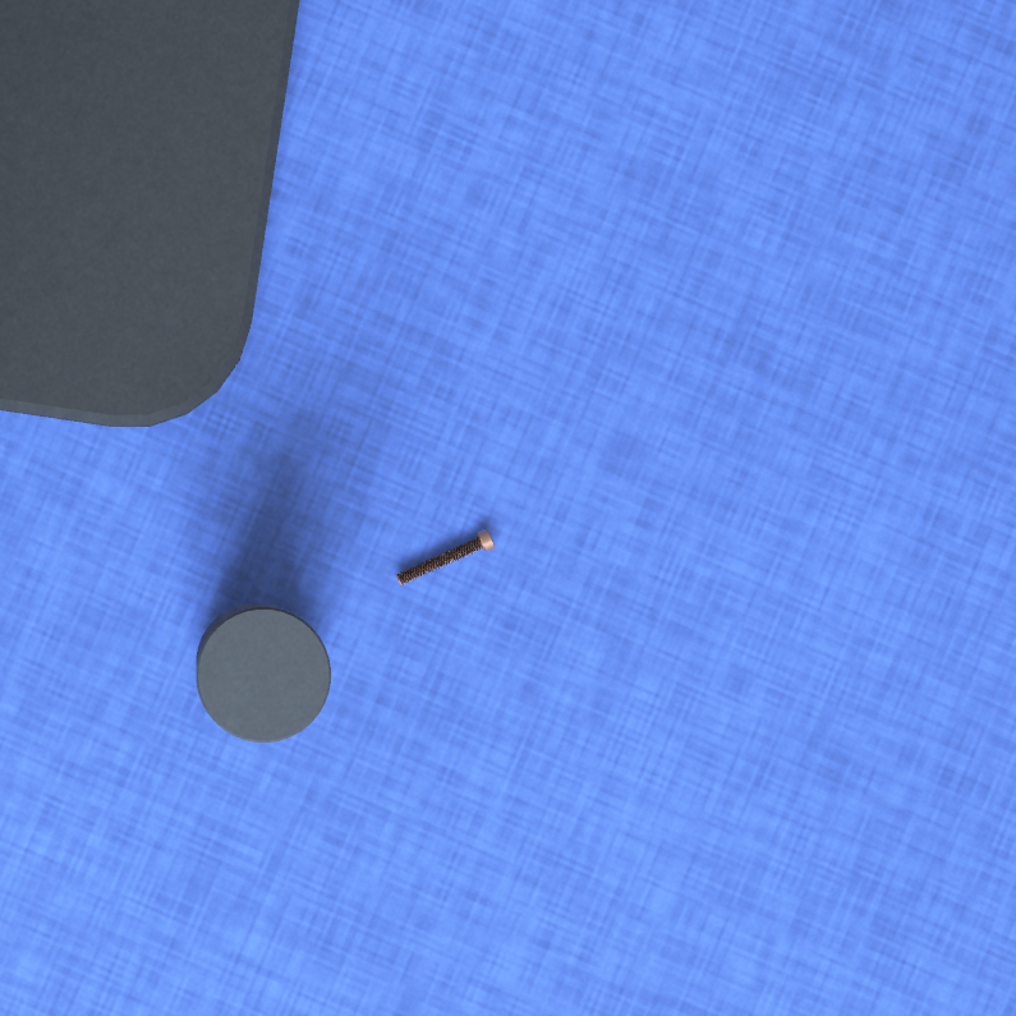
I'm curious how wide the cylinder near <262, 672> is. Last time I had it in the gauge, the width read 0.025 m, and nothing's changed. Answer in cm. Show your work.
Physical size = 2.5 cm (from the question)
So the width is 2.5 cm.
